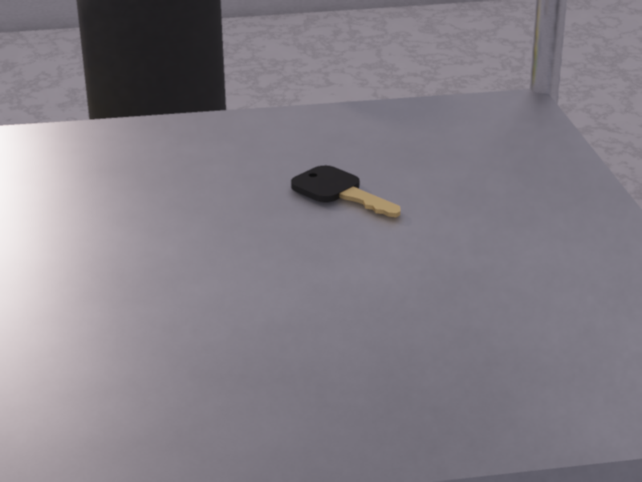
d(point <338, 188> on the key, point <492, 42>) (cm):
310.2
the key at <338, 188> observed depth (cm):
54.8
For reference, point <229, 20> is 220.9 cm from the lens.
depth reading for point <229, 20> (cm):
220.9
